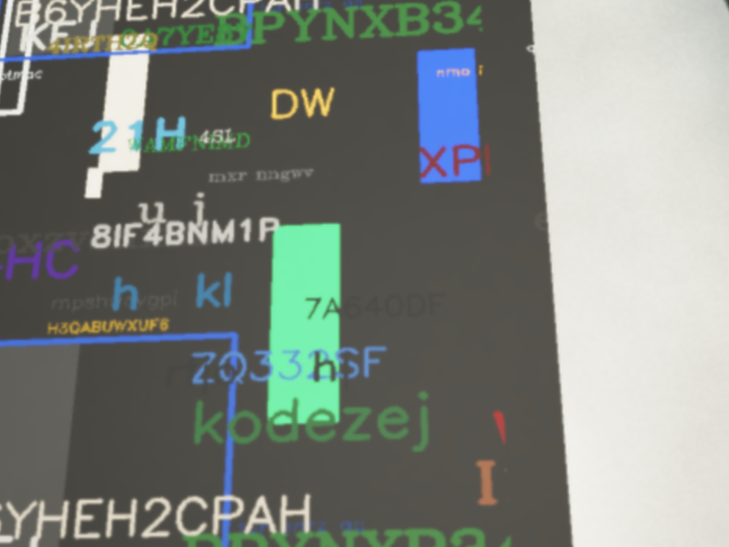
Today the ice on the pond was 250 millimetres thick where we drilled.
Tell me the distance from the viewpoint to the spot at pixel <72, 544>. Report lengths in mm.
201
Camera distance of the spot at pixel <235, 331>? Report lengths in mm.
218
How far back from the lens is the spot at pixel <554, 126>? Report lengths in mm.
263
